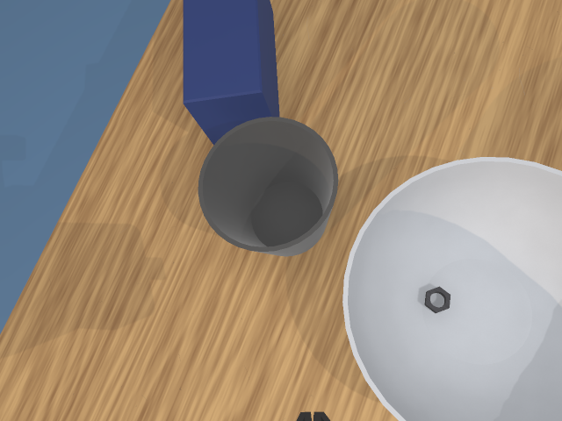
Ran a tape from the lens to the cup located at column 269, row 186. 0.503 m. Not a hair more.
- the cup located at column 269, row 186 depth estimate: 0.503 m
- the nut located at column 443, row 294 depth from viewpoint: 0.437 m
